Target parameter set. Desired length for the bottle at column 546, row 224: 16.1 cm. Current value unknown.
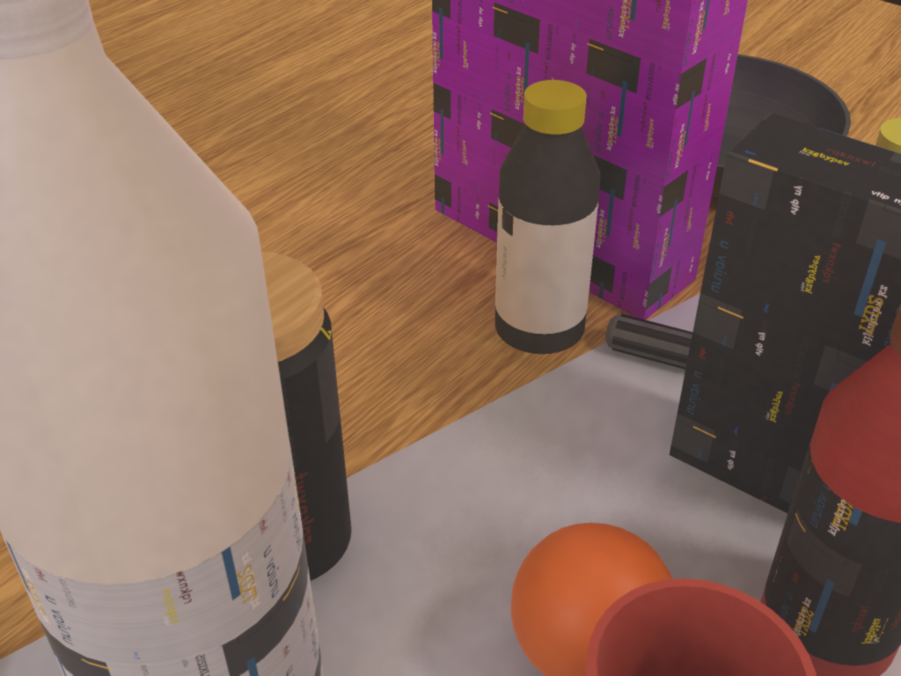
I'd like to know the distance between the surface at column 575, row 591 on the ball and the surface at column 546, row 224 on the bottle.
Approx. 20.4 cm.
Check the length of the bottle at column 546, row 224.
Approx. 15.1 cm.
